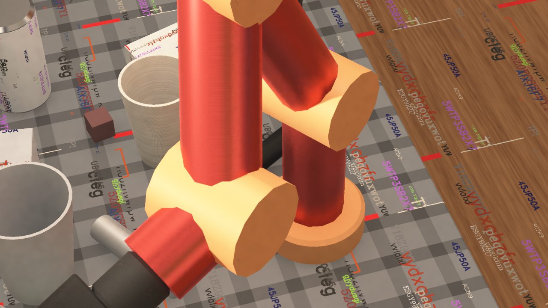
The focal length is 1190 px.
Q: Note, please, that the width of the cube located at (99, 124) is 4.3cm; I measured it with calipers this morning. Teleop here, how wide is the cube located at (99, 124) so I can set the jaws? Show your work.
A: Real size ≈ 4.3 cm (as stated)
Answer: 4.3 cm
